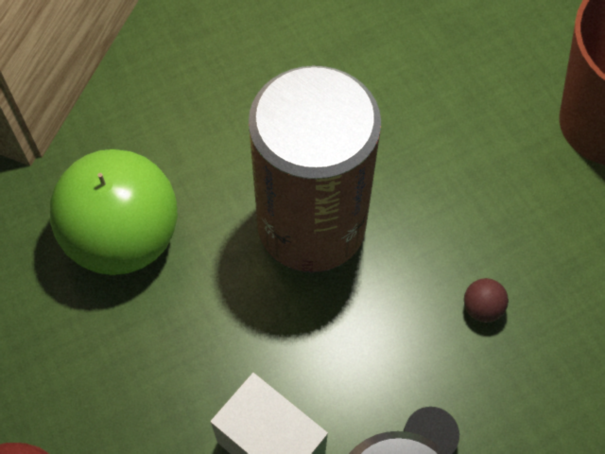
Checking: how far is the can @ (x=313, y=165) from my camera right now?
Around 45 centimeters.
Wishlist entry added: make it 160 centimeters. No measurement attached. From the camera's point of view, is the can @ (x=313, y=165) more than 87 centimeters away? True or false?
False.
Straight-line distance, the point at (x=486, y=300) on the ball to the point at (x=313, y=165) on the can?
Around 14 centimeters.
